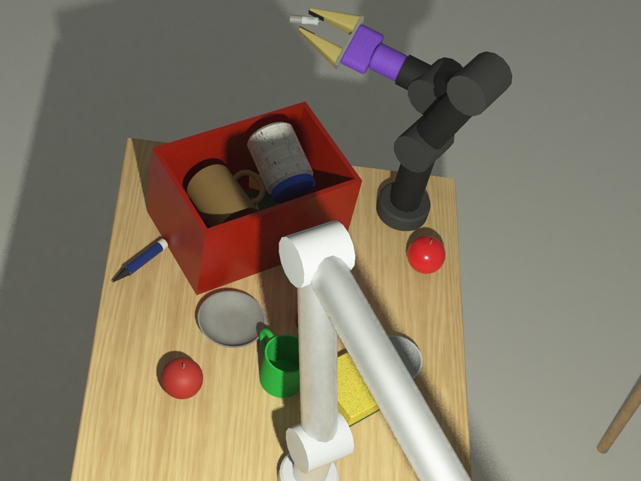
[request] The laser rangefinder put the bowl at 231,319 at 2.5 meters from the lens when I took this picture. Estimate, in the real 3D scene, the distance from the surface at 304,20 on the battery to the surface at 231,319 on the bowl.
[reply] 0.6 meters
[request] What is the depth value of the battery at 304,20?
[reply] 2.6 meters
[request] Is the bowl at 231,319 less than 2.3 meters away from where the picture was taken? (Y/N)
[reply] N
